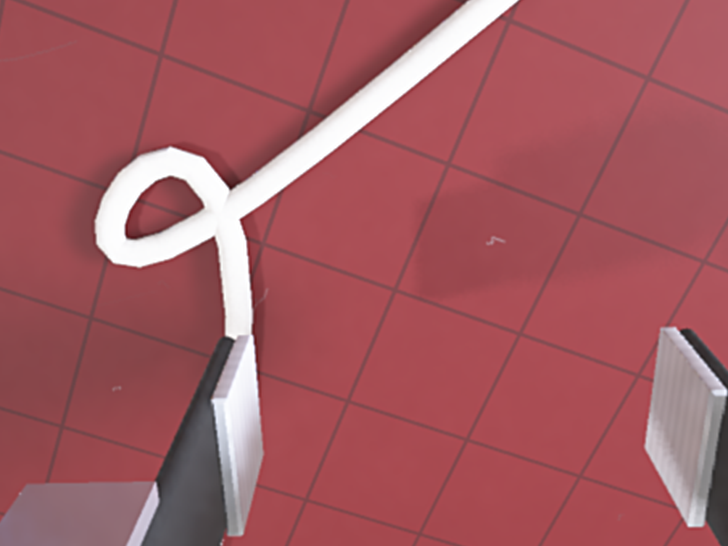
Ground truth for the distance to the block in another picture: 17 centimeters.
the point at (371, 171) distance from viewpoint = 14.6 centimeters.
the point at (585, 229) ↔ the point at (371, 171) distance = 4.6 centimeters.
